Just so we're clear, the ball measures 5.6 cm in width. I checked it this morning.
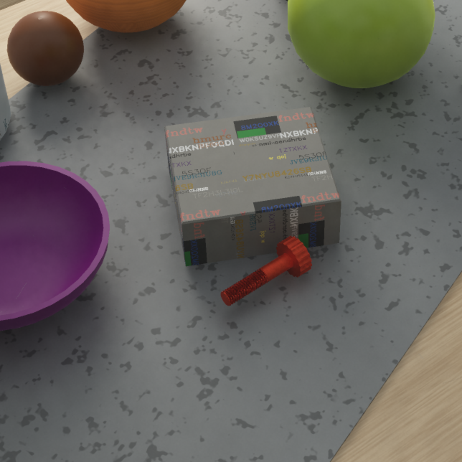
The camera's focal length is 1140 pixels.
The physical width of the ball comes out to 5.6 cm.
